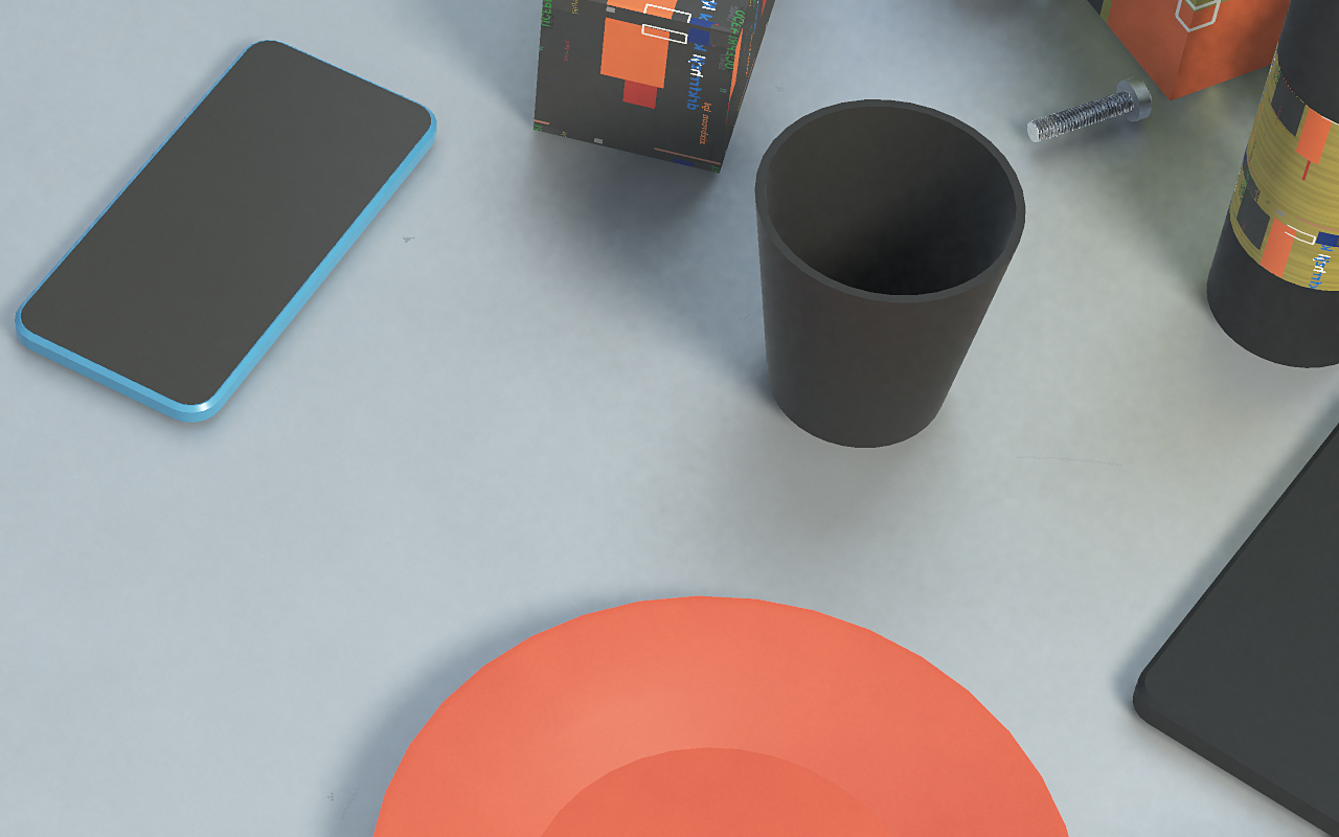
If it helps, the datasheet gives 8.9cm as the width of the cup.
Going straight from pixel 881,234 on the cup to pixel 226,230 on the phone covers 24.7cm.
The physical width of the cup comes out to 8.9cm.
